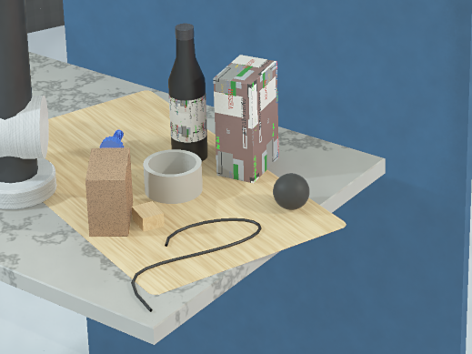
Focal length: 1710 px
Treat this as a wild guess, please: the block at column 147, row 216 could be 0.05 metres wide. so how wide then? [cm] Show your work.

Depth ≈ 261.4 cm
Edges: (133, 220), (162, 212)
Span in the image = √((162 − 133)² + (220 − 212)²) = 30 px
Physical span = depth × span in the image / focal length = 261.4 × 30 / 1710 = 4.6 cm
